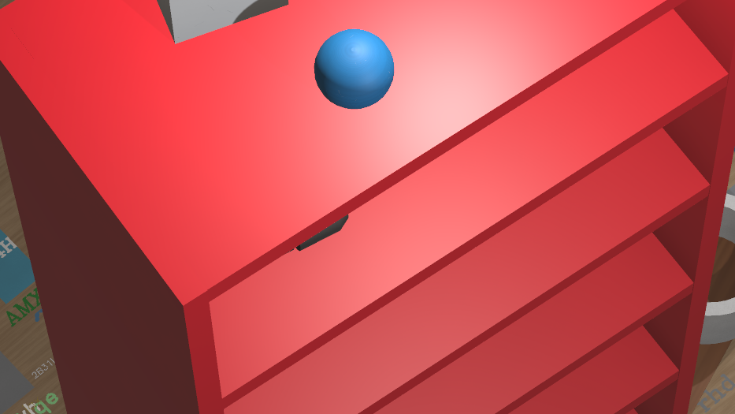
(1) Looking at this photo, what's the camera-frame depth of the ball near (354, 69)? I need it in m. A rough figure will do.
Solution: The ball near (354, 69) sits about 1.7 m away.
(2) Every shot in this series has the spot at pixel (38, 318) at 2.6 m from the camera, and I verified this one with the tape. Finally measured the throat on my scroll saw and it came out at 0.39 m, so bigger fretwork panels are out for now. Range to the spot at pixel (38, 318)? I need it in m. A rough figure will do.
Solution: 2.6 m, going by the figure you gave.
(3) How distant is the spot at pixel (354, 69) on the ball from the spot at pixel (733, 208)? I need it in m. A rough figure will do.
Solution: I get 0.8 m.
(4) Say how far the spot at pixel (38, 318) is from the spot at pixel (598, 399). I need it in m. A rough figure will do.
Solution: 0.5 m
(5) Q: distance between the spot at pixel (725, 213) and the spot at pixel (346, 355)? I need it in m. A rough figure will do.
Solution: Straight line: 0.6 m.
